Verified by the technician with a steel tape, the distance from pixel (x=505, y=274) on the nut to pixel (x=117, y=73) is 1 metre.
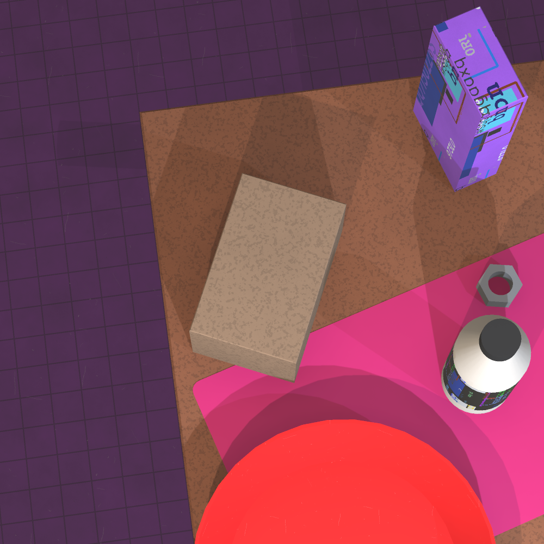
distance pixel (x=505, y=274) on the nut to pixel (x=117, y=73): 1 metre
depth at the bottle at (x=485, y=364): 1.2 metres
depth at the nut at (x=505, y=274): 1.4 metres
